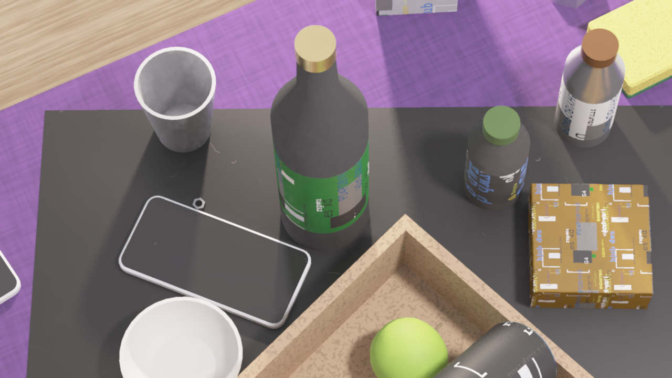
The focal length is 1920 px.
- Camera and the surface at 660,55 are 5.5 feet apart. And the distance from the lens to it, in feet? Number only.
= 5.5
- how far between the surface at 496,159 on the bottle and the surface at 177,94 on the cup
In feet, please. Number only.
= 1
